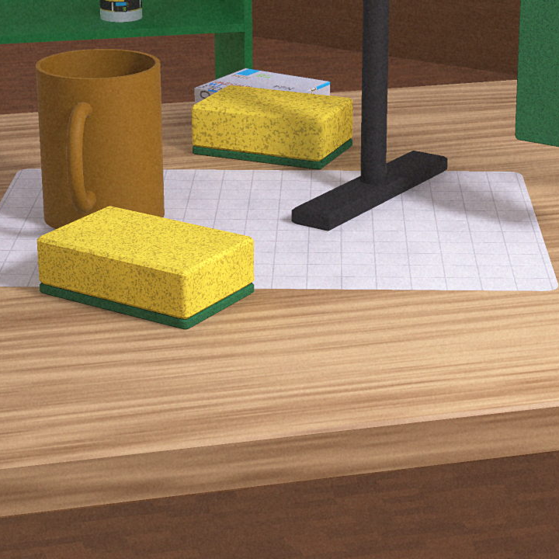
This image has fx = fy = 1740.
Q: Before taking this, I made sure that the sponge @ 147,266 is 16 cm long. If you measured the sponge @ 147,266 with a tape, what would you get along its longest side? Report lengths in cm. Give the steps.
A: True size ≈ 16.0 cm, as given
Answer: 16.0 cm
